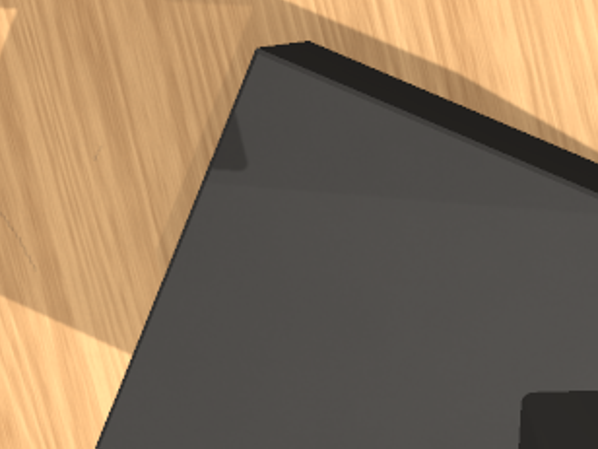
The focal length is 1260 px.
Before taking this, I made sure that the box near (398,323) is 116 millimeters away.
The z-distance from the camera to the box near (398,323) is 116 millimeters.
